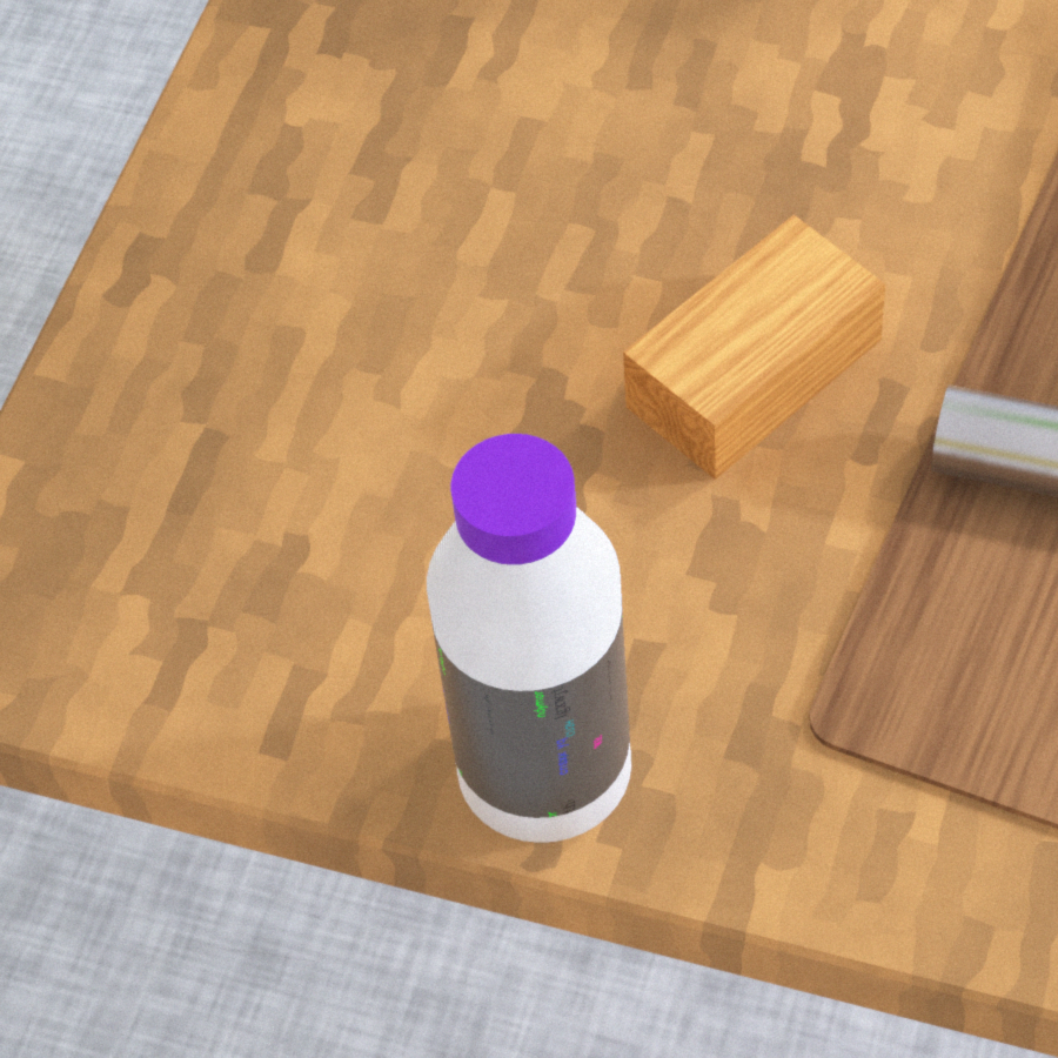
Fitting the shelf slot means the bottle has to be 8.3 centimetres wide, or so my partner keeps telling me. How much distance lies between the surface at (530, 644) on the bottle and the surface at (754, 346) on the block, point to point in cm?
17.7
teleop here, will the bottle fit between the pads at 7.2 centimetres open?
yep
